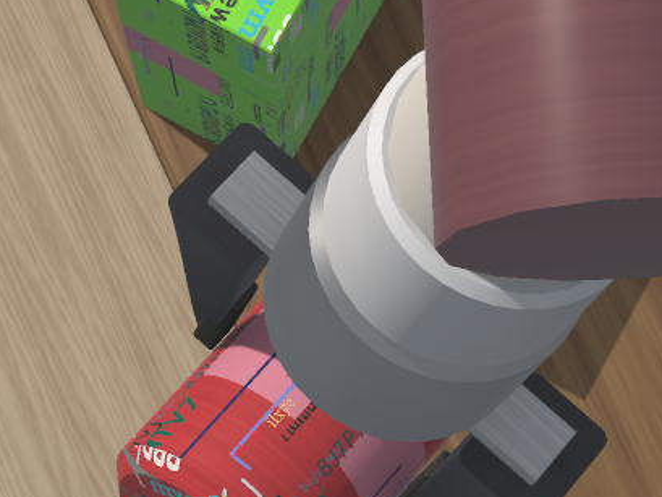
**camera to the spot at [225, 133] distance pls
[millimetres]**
1004 millimetres.

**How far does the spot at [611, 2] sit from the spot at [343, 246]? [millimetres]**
141 millimetres.

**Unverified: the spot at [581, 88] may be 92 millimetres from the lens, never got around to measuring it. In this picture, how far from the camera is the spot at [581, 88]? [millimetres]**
548 millimetres.

